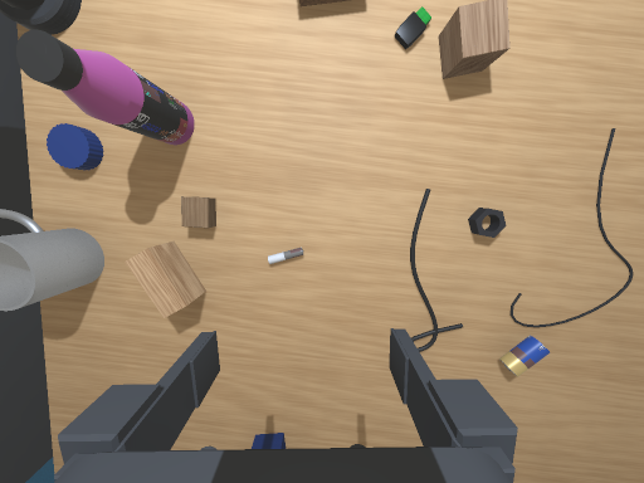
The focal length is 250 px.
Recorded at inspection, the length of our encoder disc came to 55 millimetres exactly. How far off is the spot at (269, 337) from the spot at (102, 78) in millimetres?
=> 309
